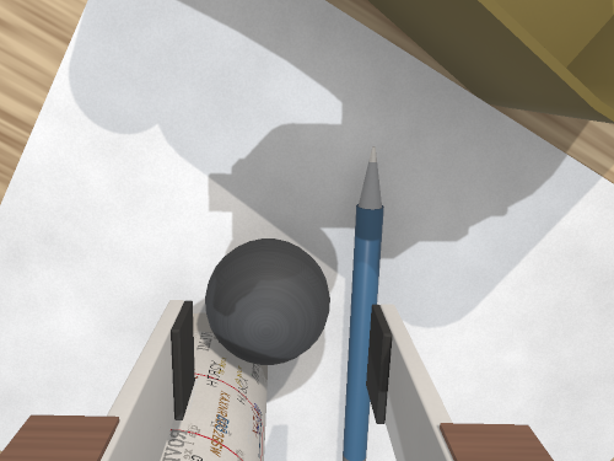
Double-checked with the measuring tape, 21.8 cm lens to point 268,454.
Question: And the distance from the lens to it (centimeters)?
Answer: 21.8

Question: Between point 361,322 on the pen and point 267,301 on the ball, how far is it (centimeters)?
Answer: 5.2

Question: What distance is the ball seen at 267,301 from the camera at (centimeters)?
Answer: 15.1

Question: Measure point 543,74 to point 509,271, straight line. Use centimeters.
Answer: 10

